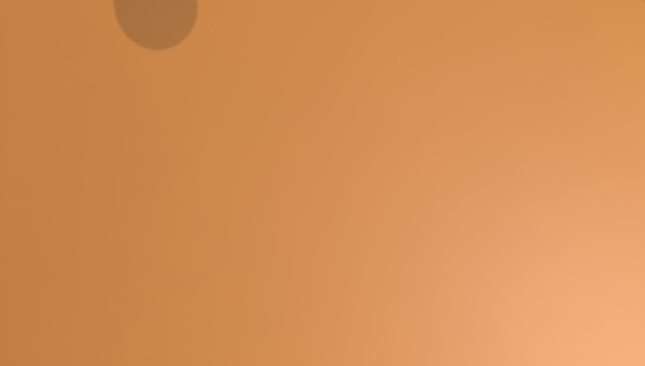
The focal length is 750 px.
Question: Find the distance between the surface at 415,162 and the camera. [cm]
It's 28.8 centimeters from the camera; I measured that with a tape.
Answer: 28.8 centimeters.

